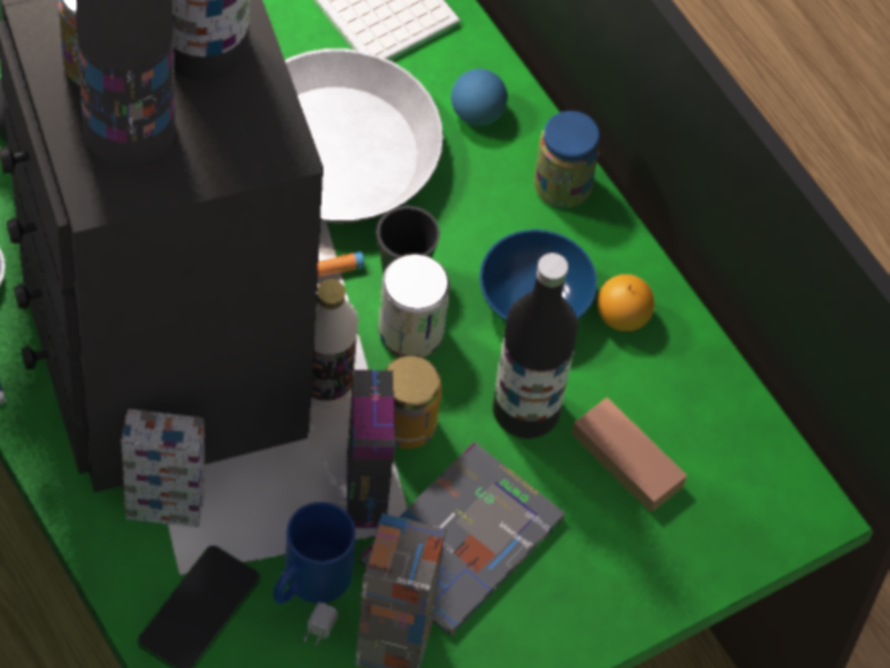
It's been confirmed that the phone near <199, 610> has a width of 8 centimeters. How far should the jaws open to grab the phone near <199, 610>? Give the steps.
Physical span: about 8.0 cm (your figure)
There's nothing to calculate: the width is 8.0 cm.
